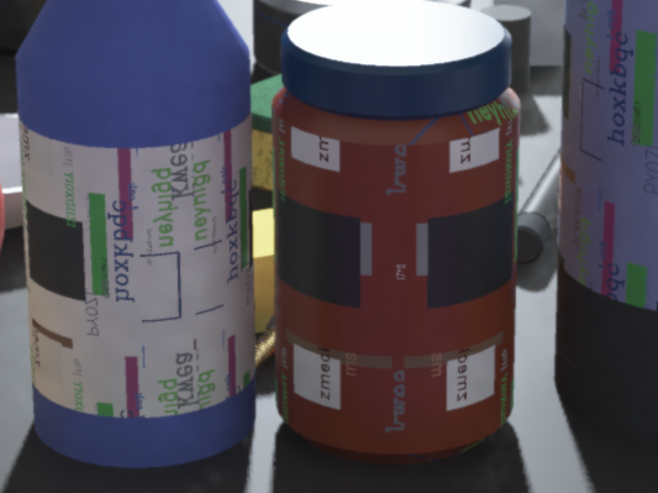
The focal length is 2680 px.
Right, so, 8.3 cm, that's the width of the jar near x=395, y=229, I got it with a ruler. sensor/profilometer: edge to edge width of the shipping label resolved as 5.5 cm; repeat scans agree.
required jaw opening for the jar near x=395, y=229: 8.3 cm
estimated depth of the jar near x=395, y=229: 88.8 cm
